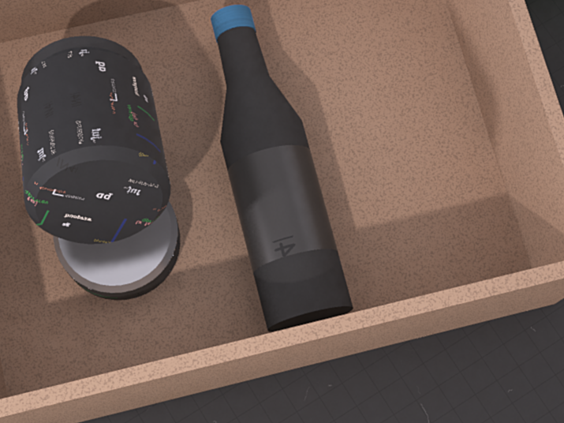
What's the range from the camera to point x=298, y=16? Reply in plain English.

I'd say 0.768m.

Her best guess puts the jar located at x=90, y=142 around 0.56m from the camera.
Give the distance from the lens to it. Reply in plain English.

0.589m, roughly.

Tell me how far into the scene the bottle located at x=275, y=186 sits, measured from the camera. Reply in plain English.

Approximately 0.666m.

